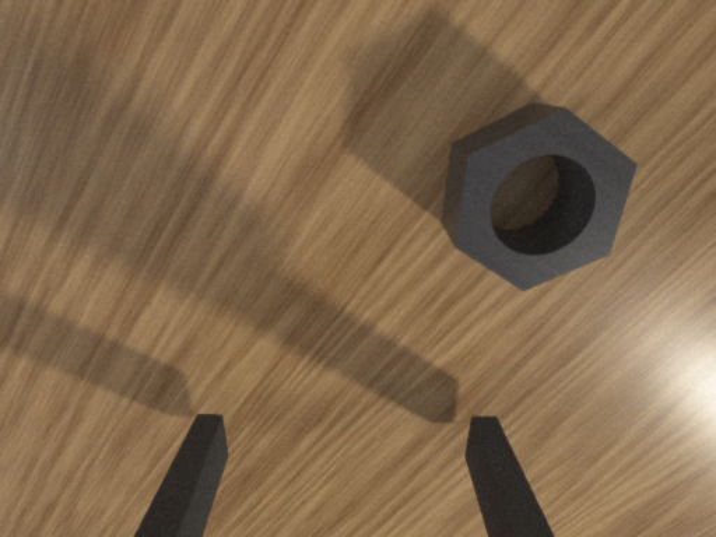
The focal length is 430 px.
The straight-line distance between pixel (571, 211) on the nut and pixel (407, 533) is 121 millimetres.
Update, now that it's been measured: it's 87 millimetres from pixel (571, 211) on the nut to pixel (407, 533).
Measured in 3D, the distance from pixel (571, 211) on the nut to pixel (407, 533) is 87 millimetres.
